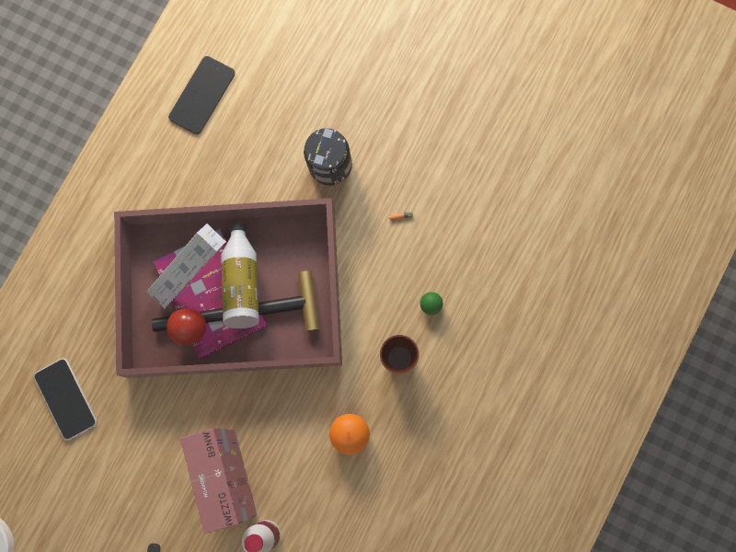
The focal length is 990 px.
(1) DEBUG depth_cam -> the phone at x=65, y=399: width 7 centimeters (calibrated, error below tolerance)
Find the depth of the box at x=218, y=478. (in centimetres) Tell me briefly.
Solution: Depth: 166 cm.
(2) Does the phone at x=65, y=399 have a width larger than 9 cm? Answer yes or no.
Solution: No
